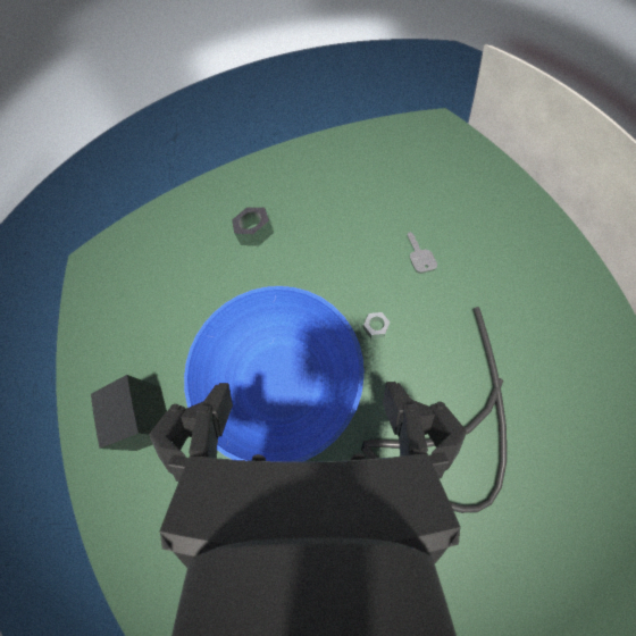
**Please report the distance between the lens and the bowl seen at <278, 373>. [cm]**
23.3

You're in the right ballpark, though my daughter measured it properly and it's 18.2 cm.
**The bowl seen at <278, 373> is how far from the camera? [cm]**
18.2

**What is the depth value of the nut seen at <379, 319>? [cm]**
18.8

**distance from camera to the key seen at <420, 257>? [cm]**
20.5

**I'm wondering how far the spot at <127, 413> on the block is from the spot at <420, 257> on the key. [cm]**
23.1

